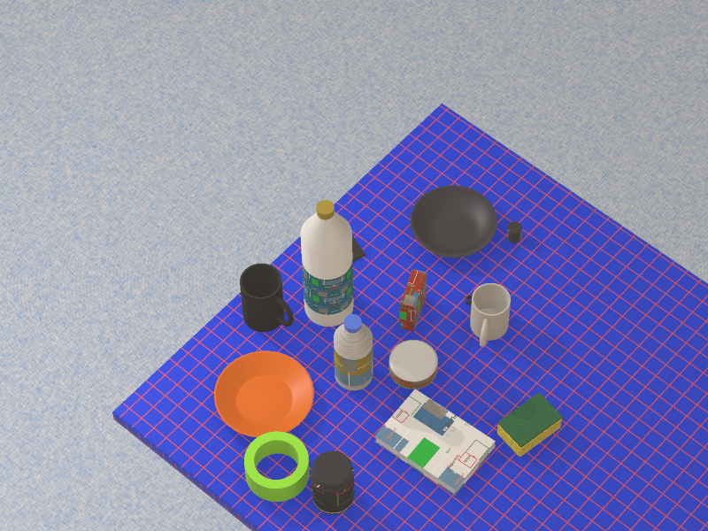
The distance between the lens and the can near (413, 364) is 3.8 meters.
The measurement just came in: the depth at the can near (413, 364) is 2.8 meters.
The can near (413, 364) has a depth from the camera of 2.8 meters.
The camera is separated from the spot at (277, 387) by 2.8 meters.
